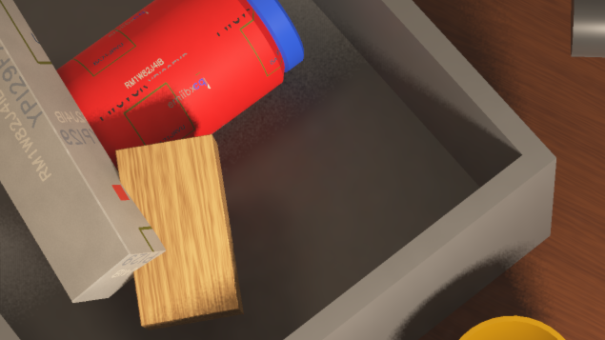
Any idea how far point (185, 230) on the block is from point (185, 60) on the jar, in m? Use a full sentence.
The distance from point (185, 230) on the block to point (185, 60) on the jar is 0.11 m.
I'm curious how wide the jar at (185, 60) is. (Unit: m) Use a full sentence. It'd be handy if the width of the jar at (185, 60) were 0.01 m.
The width across the jar at (185, 60) works out to 0.08 m.
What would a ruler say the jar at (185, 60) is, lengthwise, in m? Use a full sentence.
Along its longest axis, the jar at (185, 60) measures 0.13 m.
